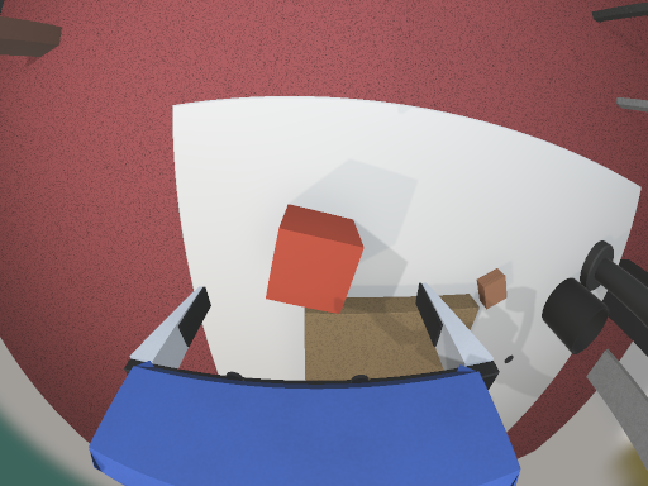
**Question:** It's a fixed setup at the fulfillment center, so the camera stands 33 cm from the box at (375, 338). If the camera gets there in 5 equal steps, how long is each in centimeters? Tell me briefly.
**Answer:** It works out to 6.6 centimeters.

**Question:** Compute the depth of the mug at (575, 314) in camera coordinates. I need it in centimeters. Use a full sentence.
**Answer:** Along the camera's viewing axis, the mug at (575, 314) is 29.8 centimeters out.

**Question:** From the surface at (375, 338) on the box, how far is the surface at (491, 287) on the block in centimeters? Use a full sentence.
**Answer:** Going straight from the surface at (375, 338) on the box to the surface at (491, 287) on the block covers 18.2 centimeters.

